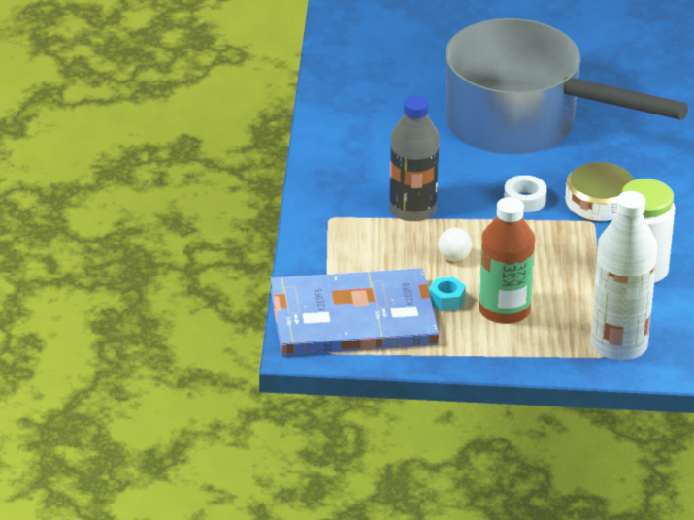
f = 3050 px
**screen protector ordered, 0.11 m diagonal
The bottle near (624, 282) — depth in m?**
Approx. 3.44 m

